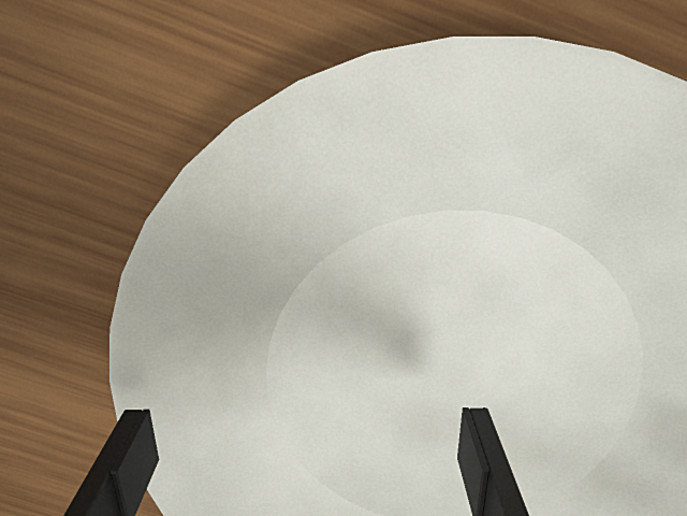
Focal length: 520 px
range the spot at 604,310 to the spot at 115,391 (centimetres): 15
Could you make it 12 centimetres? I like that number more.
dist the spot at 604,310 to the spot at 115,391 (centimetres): 15
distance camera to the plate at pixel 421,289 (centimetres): 16
